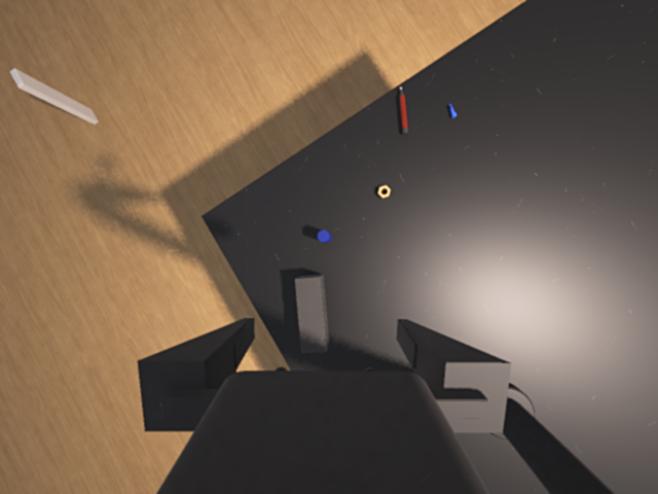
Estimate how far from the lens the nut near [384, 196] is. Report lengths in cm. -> 44.7 centimeters
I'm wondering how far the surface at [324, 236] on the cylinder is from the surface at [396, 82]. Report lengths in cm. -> 133.9 centimeters
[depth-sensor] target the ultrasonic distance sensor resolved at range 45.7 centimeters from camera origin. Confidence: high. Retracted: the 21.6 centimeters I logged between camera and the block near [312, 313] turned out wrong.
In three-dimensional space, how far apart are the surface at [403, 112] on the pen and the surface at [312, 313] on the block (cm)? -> 39.4 centimeters
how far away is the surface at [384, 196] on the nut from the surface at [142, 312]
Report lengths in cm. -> 167.8 centimeters
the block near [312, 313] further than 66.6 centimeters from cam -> No
